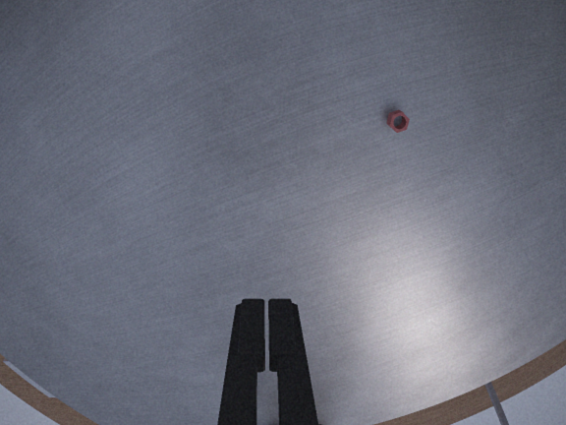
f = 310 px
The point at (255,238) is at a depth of 18 cm.
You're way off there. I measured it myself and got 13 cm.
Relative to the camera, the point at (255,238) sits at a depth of 13 cm.
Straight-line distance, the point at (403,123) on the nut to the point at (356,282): 8 cm.
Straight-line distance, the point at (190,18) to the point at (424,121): 9 cm.
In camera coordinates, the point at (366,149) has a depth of 11 cm.
